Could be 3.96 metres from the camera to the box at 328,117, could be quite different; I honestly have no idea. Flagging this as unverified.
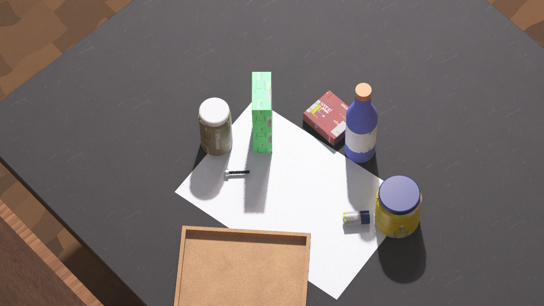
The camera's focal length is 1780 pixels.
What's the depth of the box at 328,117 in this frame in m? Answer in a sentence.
The box at 328,117 has a depth from the camera of 3.5 metres.
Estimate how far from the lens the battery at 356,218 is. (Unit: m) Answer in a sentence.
The camera sees the battery at 356,218 at a depth of 3.4 metres.
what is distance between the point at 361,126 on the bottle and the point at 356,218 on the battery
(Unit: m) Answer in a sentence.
The Euclidean distance from the point at 361,126 on the bottle to the point at 356,218 on the battery measures 0.18 metres.
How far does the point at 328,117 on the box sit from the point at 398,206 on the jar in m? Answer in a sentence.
Measured point to point, the point at 398,206 on the jar and the point at 328,117 on the box are 0.28 metres apart.
